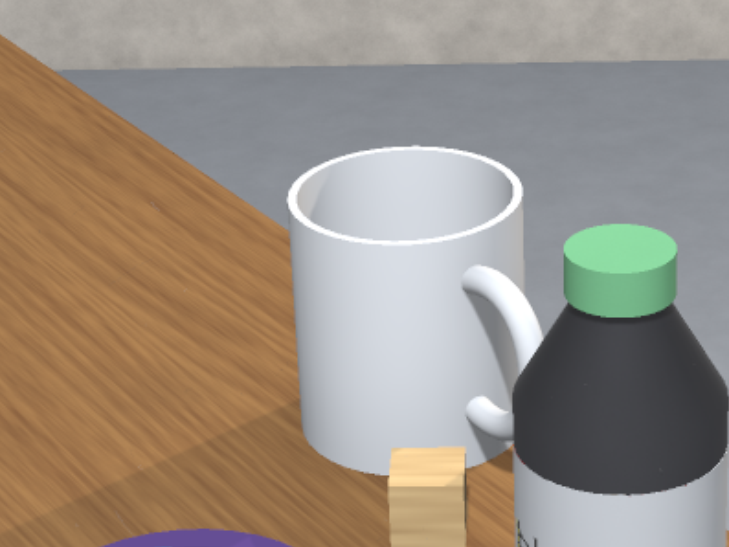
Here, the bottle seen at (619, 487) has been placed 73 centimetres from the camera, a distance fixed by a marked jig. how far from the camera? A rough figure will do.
73 centimetres

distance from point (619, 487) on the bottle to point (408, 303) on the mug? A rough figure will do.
19 centimetres

